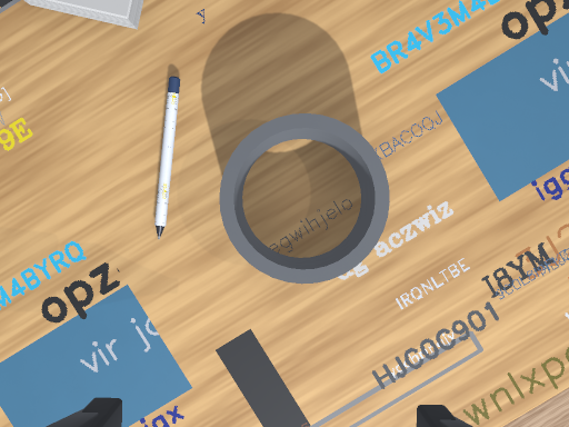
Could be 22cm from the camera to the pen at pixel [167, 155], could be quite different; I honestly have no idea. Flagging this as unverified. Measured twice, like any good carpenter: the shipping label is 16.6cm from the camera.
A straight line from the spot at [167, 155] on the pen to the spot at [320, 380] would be 17.5cm long.
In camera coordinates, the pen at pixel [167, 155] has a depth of 29.2cm.
